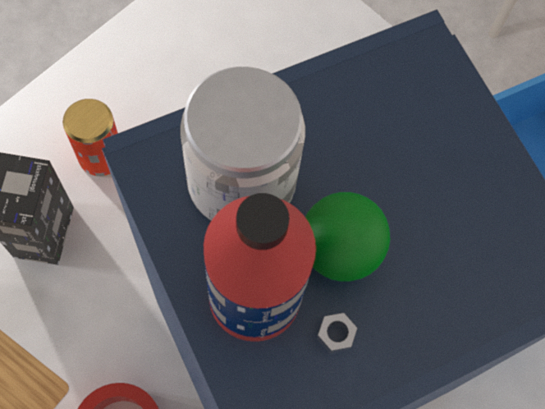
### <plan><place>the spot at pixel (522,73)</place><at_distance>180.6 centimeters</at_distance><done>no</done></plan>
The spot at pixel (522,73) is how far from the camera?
Depth: 227.9 centimeters.

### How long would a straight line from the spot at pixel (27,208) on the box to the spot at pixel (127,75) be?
33.7 centimeters or so.

